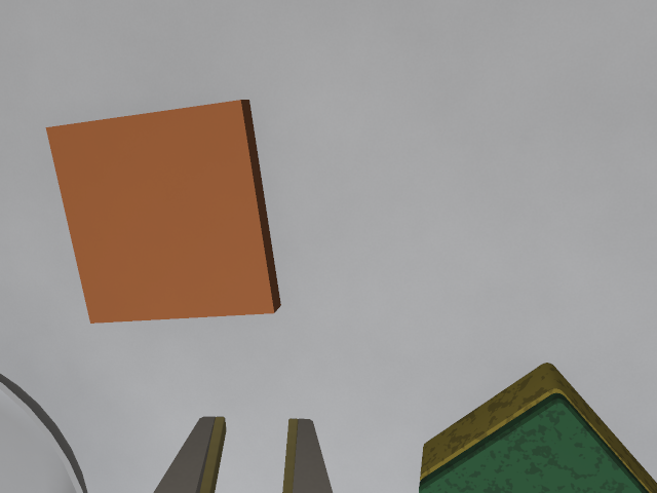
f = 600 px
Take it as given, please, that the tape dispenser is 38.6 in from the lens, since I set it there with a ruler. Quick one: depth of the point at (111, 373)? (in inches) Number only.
10.5

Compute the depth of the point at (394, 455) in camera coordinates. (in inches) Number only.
9.8

